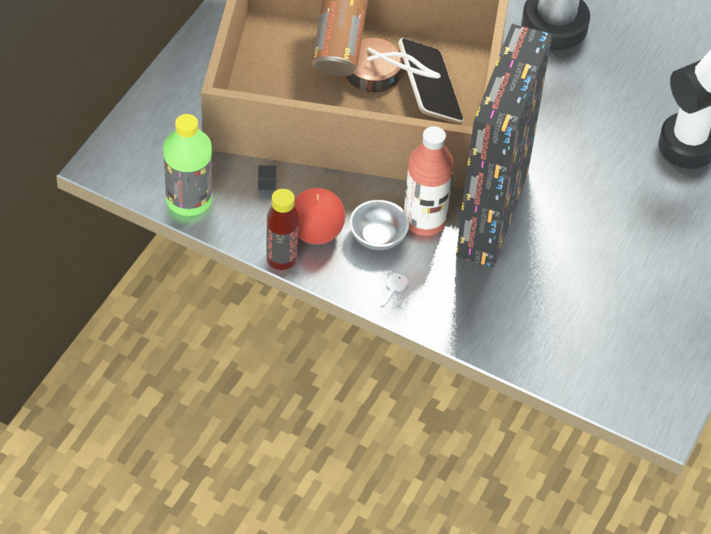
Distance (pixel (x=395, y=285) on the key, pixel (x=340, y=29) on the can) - 40 centimetres.
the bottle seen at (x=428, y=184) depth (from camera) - 274 centimetres.
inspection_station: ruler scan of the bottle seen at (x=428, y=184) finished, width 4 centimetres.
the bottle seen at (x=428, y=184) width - 4 centimetres.
